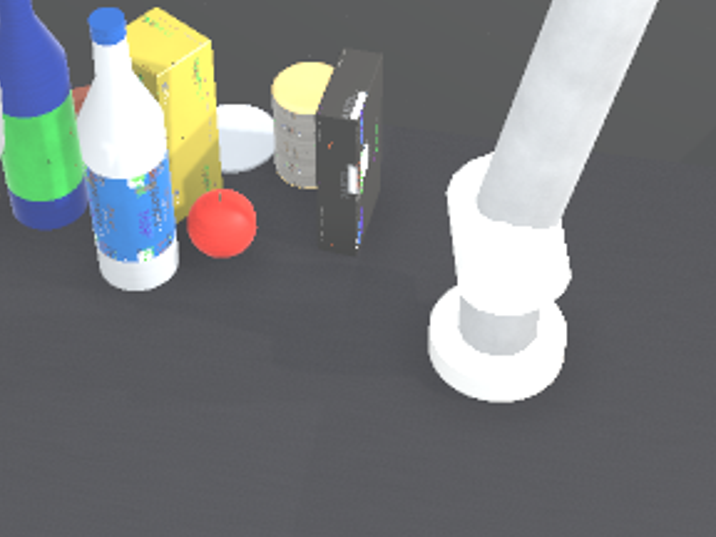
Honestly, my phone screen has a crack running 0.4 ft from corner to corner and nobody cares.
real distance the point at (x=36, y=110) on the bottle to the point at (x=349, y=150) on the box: 0.9 ft
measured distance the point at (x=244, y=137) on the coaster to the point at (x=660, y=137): 2.1 ft
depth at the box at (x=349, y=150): 4.8 ft
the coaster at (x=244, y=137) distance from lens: 5.5 ft
